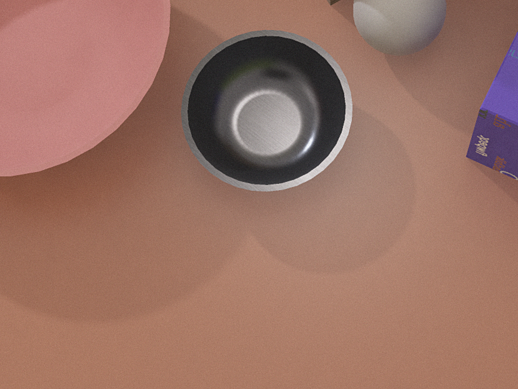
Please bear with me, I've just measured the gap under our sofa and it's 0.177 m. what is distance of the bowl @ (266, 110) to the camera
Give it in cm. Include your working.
Actual span ≈ 7.8 cm
Endpoints: (181, 110), (352, 110)
Span in pixels = 352 - 181 = 171 px
Focal length ≈ 1230 px
Depth = focal length · actual span / span in pixels = 1230 · 7.8 / 171 = 56.1 cm
